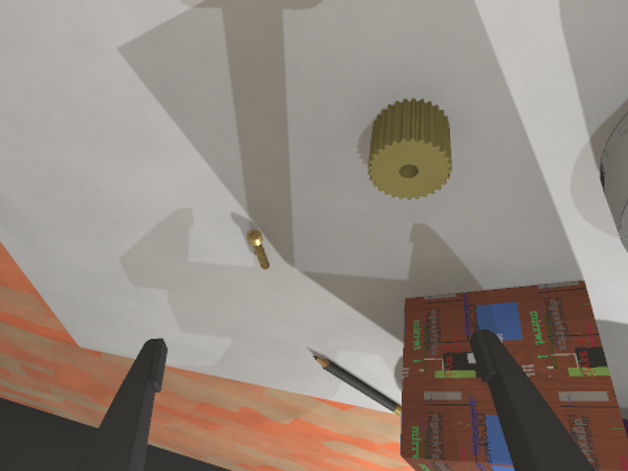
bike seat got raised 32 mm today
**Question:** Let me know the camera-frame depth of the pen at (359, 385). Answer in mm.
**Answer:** I'd say 345 mm.

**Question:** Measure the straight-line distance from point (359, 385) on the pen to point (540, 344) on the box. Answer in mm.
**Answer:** Somewhere around 167 mm.

